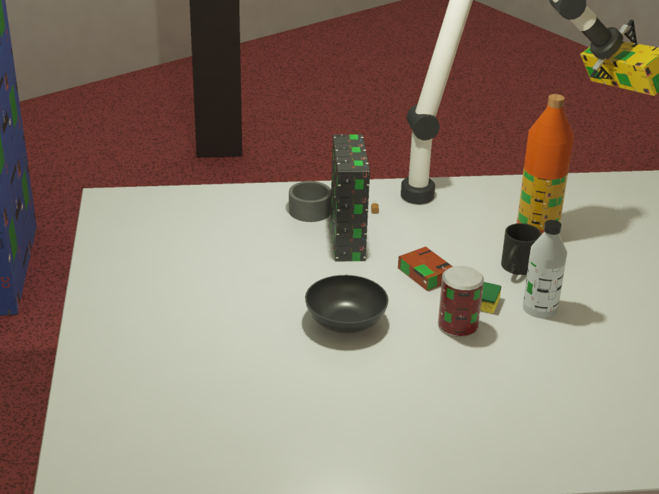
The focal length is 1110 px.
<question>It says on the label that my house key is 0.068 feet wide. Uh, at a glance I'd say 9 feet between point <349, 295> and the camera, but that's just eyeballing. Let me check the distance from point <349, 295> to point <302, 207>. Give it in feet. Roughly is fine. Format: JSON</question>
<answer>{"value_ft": 1}</answer>
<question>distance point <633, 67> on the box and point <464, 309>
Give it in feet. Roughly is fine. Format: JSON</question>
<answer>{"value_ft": 2}</answer>
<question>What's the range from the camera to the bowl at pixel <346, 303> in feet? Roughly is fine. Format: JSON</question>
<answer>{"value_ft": 7}</answer>
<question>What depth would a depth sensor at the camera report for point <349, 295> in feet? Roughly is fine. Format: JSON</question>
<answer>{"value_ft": 7}</answer>
